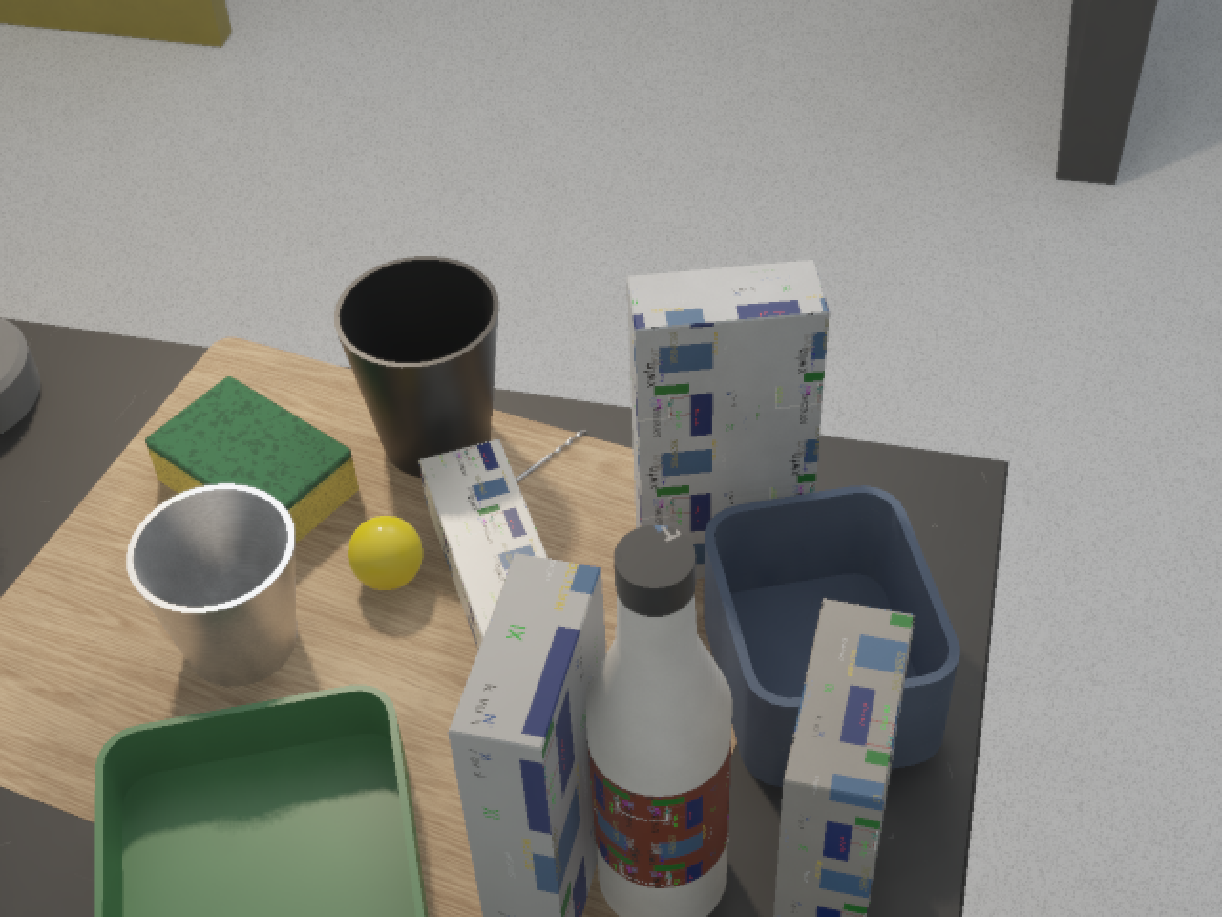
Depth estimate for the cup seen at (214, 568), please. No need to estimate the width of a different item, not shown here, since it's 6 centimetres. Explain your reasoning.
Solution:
Real size ≈ 7.7 cm
Endpoints: (134, 586), (294, 586)
Apparent size = 294 - 134 = 160 px
Focal length ≈ 1680 px
Depth = focal length · real size / apparent size = 1680 · 7.7 / 160 = 80.8 cm
